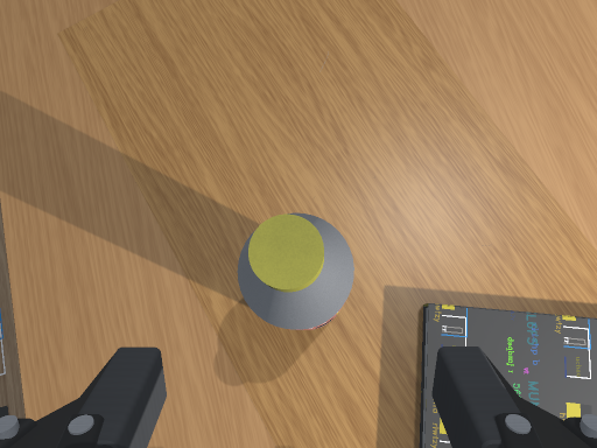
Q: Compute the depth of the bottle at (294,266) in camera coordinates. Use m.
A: 0.171 m or so.
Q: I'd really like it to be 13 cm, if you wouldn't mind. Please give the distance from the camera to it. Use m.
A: The depth is 0.171 m.
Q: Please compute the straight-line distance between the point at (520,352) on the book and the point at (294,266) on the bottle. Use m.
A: approx 0.219 m
